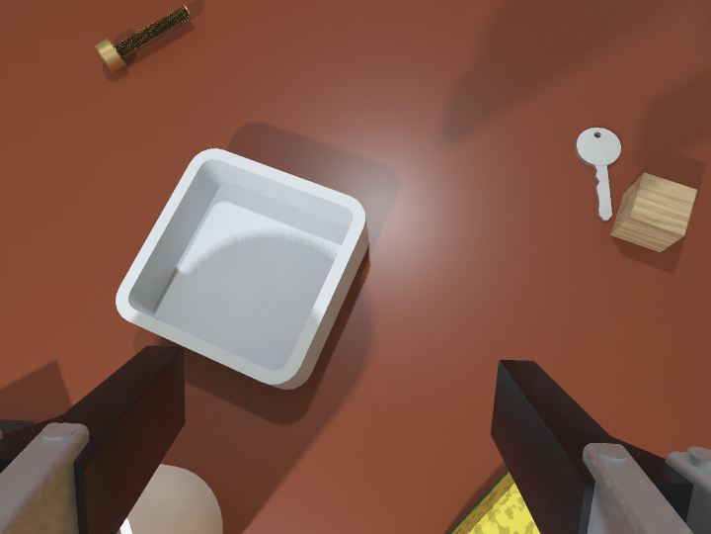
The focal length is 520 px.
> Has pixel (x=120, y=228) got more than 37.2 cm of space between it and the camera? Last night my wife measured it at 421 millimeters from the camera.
Yes
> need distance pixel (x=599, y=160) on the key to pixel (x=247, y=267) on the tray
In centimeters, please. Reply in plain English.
Going straight from pixel (x=599, y=160) on the key to pixel (x=247, y=267) on the tray covers 28.3 cm.
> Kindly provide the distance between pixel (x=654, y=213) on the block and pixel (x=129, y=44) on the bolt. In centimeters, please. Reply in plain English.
Measured in 3D, the distance from pixel (x=654, y=213) on the block to pixel (x=129, y=44) on the bolt is 44.4 cm.
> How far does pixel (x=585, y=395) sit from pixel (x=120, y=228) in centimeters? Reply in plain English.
Pixel (x=120, y=228) and pixel (x=585, y=395) are 37.2 cm apart.
